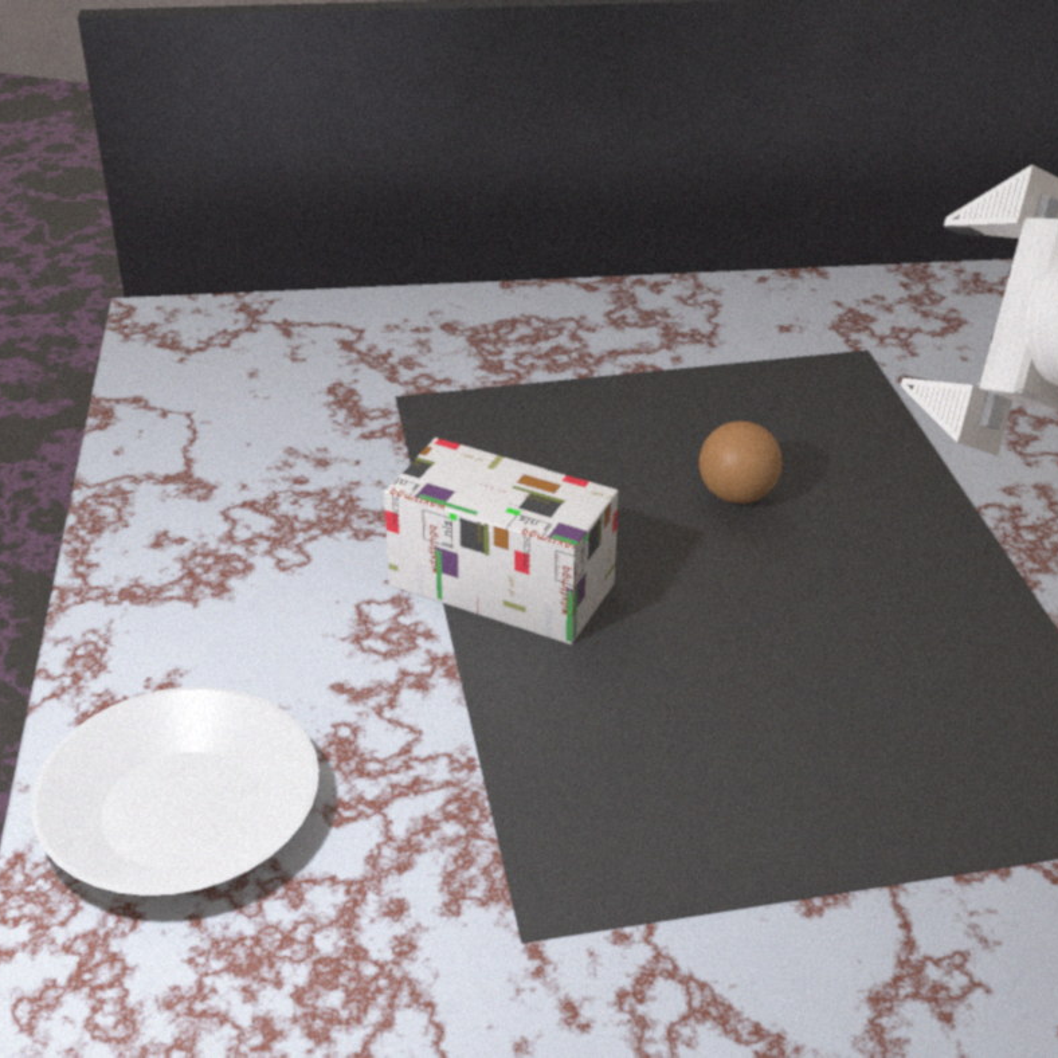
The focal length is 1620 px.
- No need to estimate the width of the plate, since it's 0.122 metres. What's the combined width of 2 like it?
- That would be 0.244 metres.
